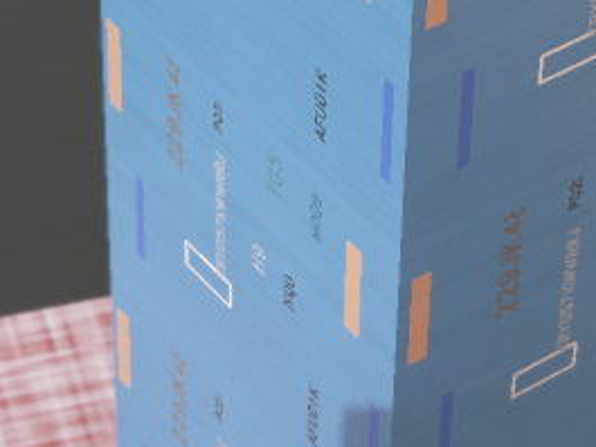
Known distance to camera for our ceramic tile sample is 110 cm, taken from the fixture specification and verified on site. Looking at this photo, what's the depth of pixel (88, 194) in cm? roughly 102.7 cm
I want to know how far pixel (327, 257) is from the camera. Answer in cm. roughly 39.4 cm
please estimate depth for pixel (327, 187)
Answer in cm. roughly 38.6 cm
